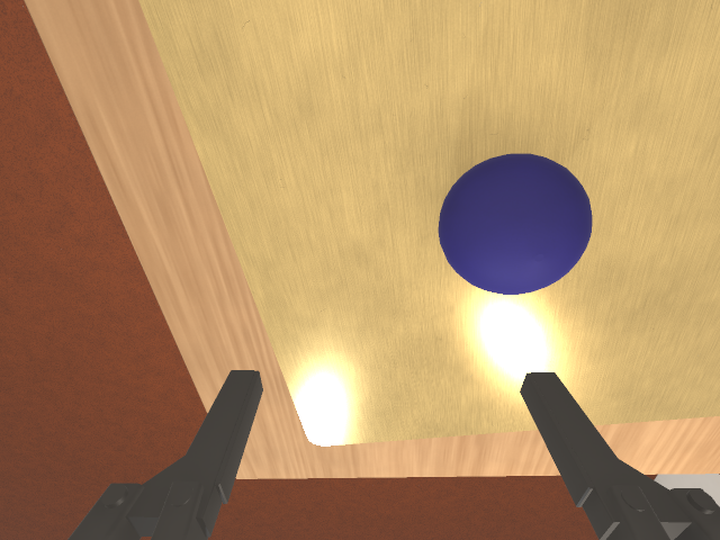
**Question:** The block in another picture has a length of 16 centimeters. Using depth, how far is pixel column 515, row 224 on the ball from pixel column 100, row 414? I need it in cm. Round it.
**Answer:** 217 centimeters

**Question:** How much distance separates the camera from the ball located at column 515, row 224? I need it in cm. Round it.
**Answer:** 13 centimeters

